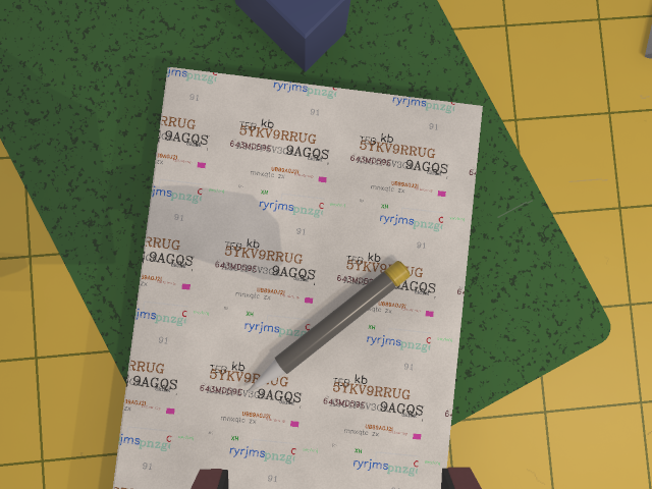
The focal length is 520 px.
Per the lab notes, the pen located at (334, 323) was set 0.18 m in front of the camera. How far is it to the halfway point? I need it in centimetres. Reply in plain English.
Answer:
That would be 9 cm.
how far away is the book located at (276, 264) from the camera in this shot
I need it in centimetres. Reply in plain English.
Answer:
It's 18.8 cm away.
